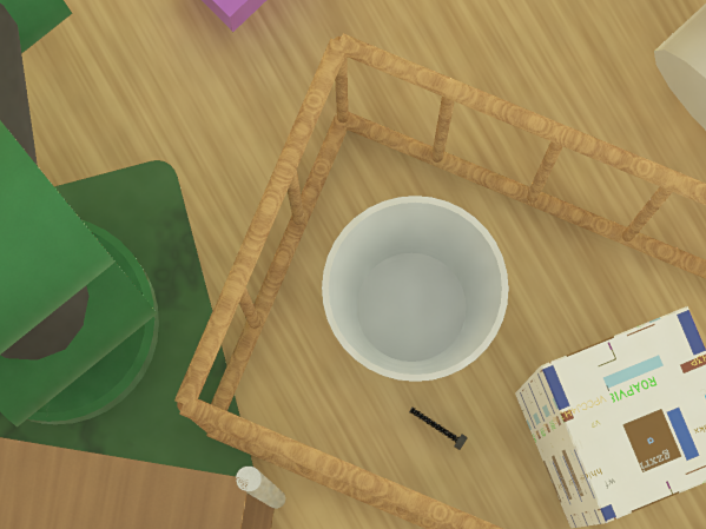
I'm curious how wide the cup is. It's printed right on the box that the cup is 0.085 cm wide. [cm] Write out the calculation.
0.085 cm can't be right, so I'll go by the picture.
Depth ≈ 119.1 cm
Opposite edges: (349, 222), (480, 353)
Size in pixels = √((480 − 349)² + (353 − 222)²) = 185 px
Focal length ≈ 2600 px
Actual size = depth × size in pixels ÷ focal length = 119.1 × 185 ÷ 2600 = 8.5 cm
